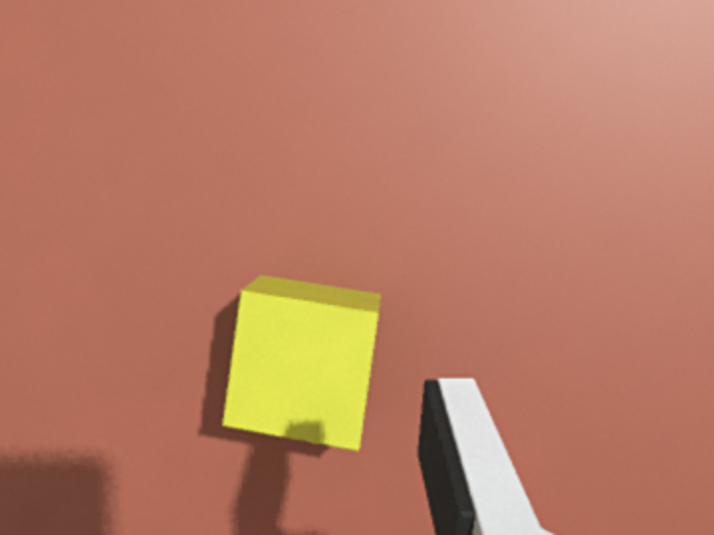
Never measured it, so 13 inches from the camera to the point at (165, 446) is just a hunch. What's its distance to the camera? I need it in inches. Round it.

11 inches

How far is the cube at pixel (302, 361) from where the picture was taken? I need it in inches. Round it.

9 inches

